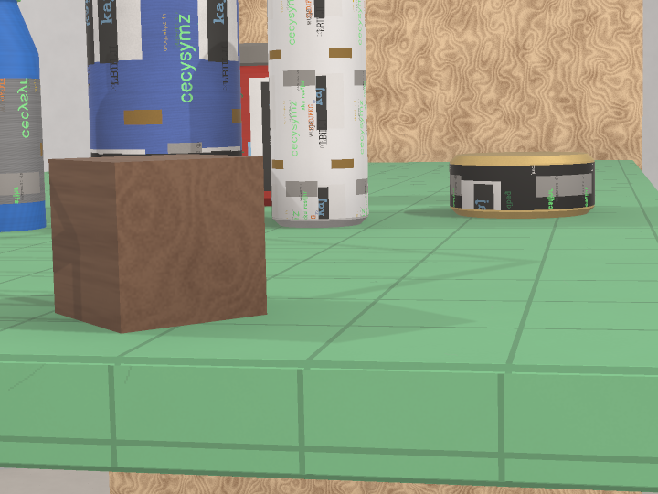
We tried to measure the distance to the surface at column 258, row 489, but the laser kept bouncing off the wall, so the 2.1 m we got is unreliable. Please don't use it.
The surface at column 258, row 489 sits 1.599 m from the camera.
